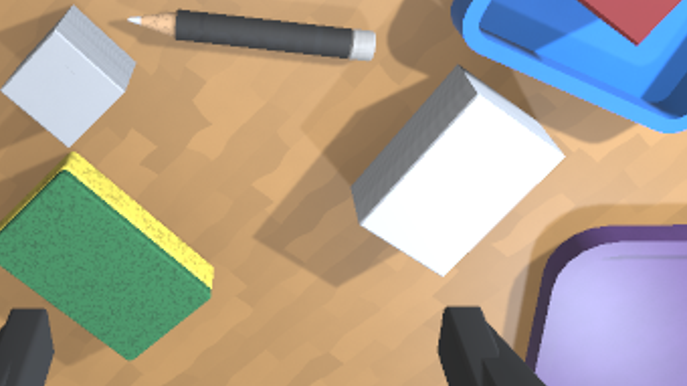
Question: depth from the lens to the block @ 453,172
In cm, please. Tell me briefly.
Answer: Close to 33 centimeters.

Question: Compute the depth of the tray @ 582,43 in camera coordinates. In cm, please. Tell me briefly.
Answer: I'd say 34.3 centimeters.

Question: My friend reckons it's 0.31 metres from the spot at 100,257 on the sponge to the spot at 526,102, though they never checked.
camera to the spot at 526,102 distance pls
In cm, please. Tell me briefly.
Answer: Its depth is about 35.7 centimeters.

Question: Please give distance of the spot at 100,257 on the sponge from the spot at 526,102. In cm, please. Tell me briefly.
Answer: Roughly 20.4 centimeters in a straight line.

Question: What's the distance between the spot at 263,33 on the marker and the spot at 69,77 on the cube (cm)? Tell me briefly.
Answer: Looks like 8 centimeters.

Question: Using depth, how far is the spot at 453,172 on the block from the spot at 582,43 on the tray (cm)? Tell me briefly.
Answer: Somewhere around 7.8 centimeters.

